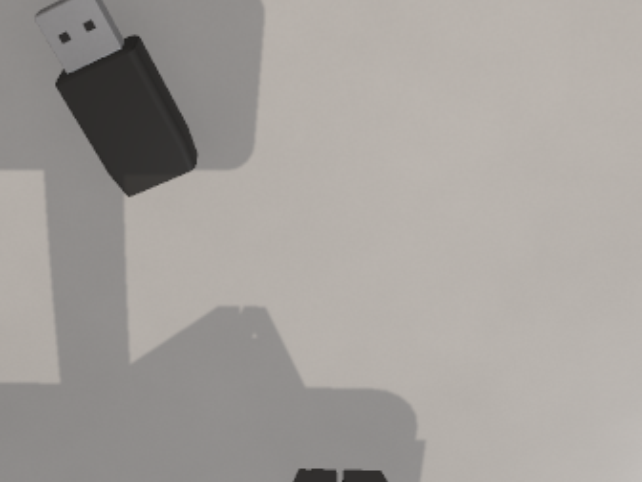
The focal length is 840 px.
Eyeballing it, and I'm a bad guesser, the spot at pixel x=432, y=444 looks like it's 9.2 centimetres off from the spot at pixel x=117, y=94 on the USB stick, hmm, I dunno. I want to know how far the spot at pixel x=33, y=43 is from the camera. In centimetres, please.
Approx. 15.9 cm.
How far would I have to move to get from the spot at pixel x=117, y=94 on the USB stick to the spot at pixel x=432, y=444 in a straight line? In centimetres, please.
Approx. 12.2 cm.
